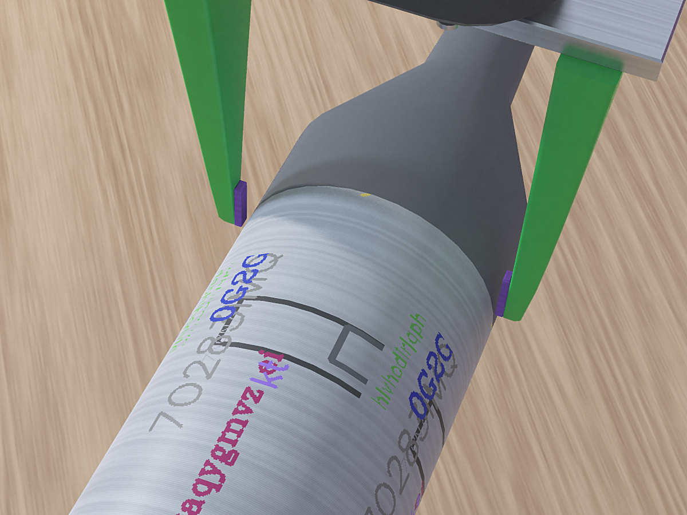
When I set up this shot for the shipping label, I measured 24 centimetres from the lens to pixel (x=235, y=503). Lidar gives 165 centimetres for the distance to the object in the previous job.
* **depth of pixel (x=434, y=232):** 29 centimetres.
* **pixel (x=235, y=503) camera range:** 24 centimetres.
